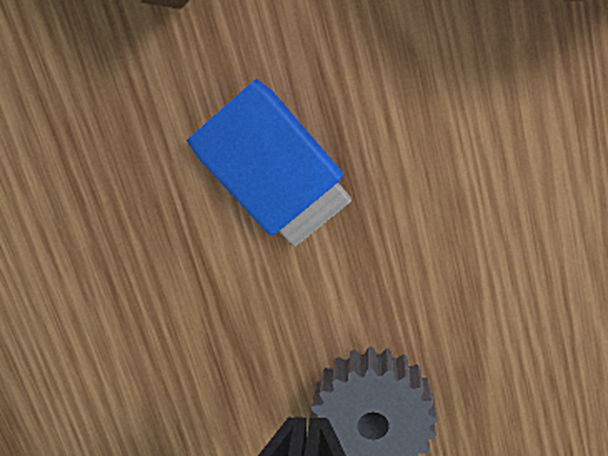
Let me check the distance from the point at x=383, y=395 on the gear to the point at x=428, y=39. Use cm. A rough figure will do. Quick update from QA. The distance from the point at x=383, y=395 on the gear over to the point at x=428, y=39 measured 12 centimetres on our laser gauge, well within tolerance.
Straight line: 12 centimetres.
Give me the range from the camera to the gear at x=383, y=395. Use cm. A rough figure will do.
It's 22 centimetres away.
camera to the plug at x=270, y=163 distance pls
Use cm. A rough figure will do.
It's 20 centimetres away.
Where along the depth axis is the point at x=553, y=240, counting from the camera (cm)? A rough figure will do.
The camera is 21 centimetres from the point at x=553, y=240.
